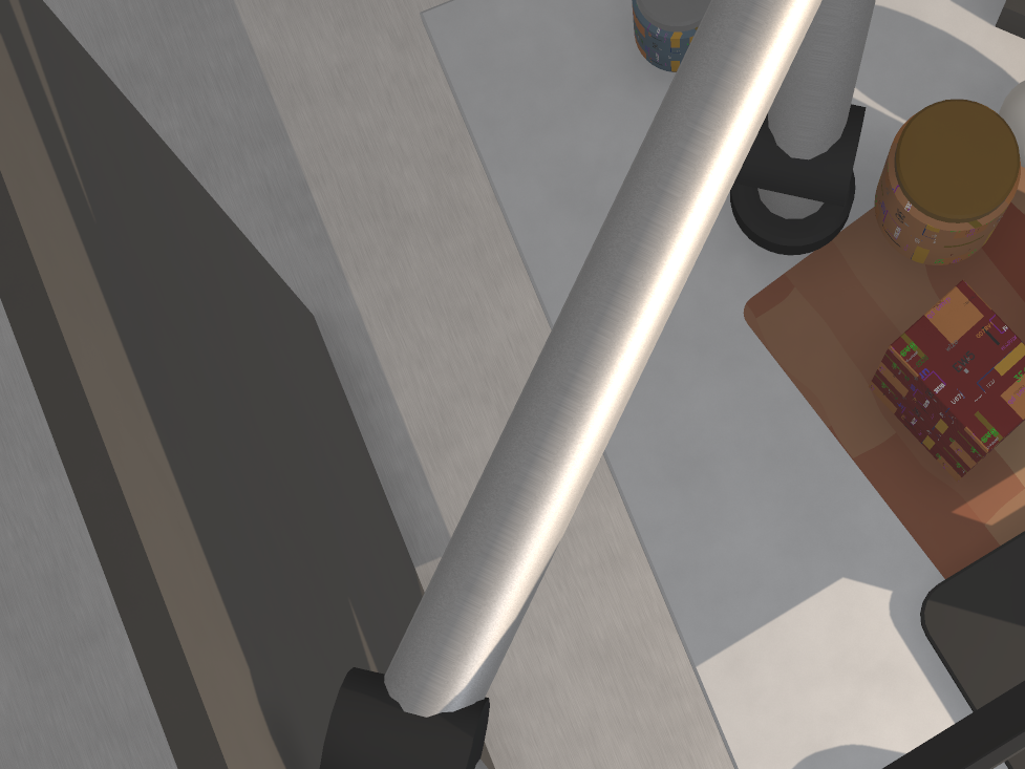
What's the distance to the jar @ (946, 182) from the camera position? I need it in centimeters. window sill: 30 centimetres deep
Approx. 135 centimetres.
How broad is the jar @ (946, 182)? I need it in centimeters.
Approx. 8 centimetres.
